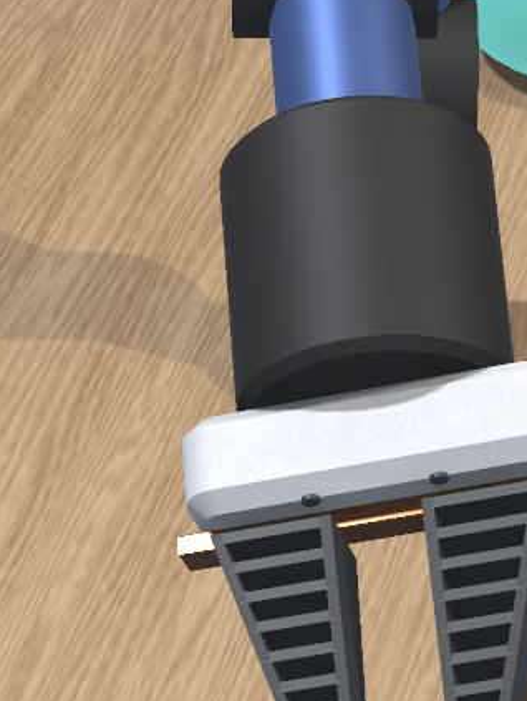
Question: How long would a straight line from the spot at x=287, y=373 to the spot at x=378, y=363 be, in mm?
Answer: 24

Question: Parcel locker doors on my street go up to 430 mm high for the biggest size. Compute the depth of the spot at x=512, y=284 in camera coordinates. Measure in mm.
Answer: 1443

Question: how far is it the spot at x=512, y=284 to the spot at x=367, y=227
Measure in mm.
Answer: 423

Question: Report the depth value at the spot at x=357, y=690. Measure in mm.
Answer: 1008

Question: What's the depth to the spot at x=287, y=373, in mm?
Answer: 1019

